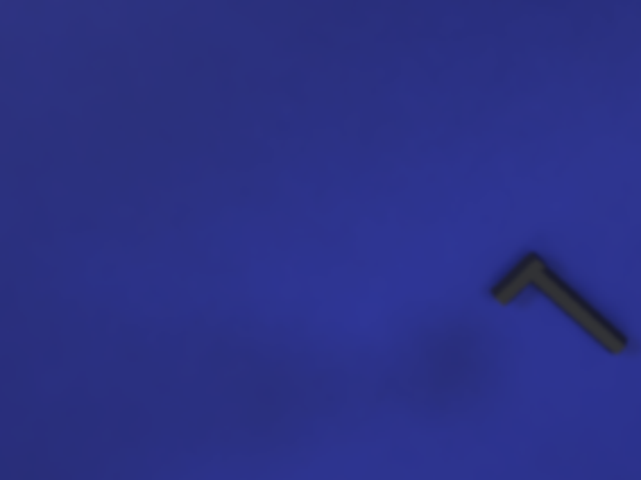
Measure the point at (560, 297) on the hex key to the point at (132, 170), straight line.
Approx. 0.114m
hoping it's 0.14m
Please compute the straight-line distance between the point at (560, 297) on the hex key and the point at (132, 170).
Approx. 0.114m
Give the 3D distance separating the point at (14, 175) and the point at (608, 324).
Approx. 0.158m
